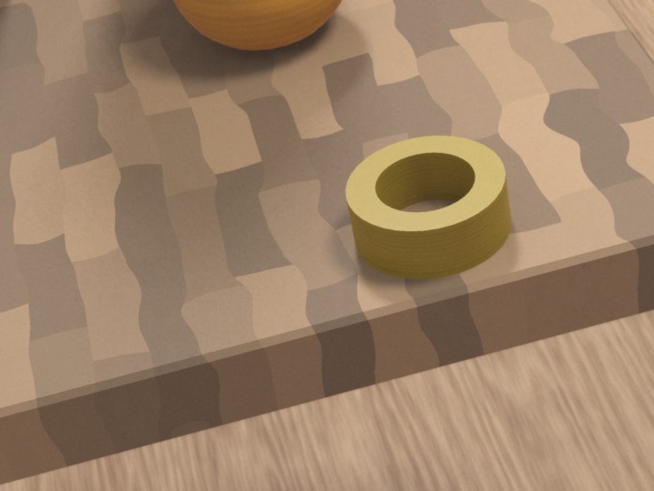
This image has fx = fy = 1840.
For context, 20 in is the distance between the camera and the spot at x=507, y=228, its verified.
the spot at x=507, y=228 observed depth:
20 in
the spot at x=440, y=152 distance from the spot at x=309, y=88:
3 in
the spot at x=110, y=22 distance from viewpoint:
25 in
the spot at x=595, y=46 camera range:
23 in
